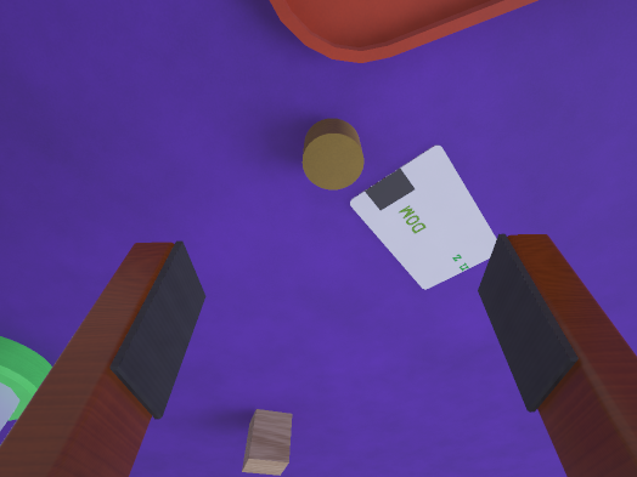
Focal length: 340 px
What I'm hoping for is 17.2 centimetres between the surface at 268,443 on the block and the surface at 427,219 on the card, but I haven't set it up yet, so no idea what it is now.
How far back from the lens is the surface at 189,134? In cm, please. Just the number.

15.9

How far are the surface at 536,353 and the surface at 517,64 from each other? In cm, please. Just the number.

12.3

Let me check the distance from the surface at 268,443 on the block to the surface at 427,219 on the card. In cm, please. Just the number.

23.7

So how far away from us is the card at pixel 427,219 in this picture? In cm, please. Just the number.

18.5

